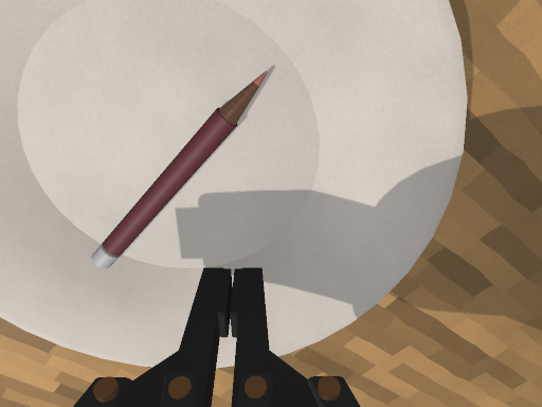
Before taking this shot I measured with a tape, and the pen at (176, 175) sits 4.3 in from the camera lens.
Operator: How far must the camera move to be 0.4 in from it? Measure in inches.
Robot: That comes to 3.9 in.
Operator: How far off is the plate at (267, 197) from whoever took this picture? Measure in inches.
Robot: Depth: 4.9 in.
